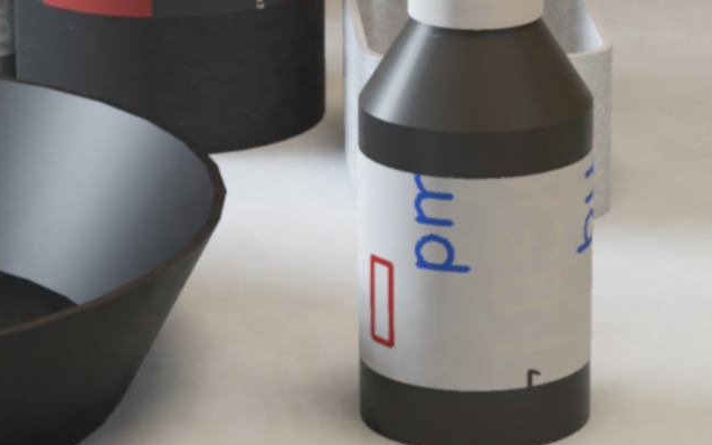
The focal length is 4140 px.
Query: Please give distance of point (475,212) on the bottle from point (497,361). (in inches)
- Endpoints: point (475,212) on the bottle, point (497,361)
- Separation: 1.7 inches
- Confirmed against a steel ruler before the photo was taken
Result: Based on your figure, 1.7 inches.
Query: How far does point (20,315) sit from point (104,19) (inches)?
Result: 7.2 inches
